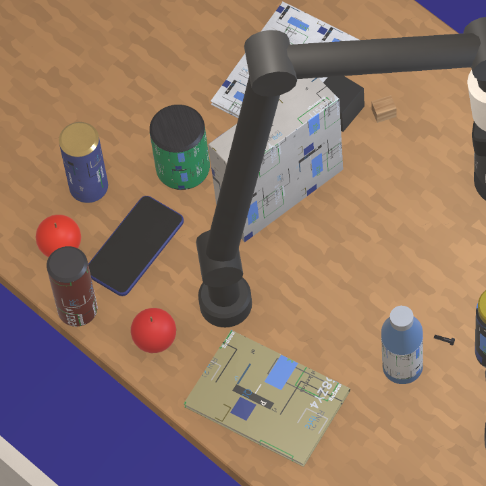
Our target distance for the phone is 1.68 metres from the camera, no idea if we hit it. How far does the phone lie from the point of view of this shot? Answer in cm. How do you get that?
True size ≈ 14.2 cm
Edge pixels: (102, 285), (165, 206)
Apparent size = √((165 − 102)² + (285 − 206)²) = 101 px
Focal length ≈ 2960 px
Distance = focal length × true size / apparent size = 2960 × 14.2 / 101 = 416.2 cm
